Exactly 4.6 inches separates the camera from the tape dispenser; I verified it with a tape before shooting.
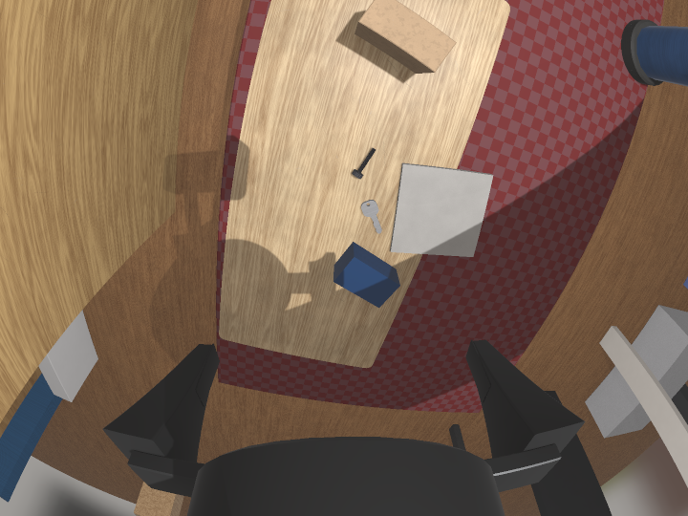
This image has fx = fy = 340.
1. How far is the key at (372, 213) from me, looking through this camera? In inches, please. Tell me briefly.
The camera is separated from the key at (372, 213) by 14.9 inches.
